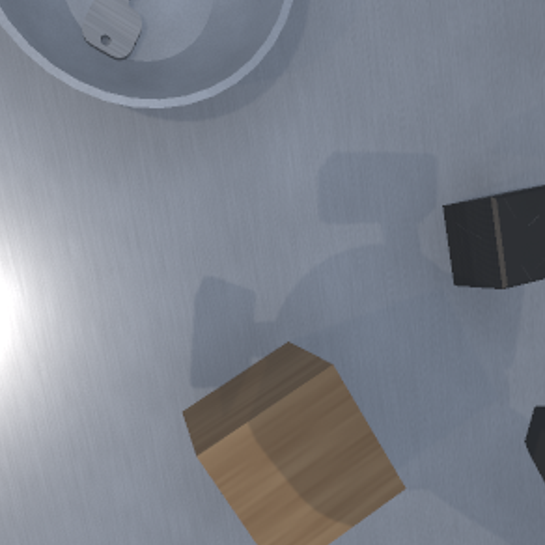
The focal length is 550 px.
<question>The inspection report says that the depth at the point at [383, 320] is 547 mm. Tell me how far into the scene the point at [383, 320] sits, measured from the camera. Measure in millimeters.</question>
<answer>547 mm</answer>
